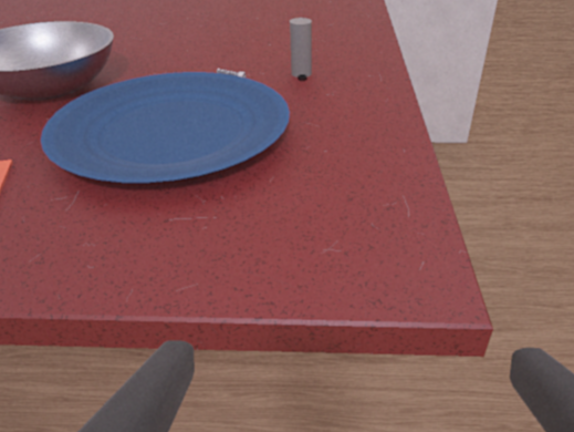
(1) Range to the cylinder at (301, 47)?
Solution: ~56 centimeters
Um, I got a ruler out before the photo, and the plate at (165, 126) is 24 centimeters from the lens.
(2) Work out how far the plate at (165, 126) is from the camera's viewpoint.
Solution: 24 centimeters
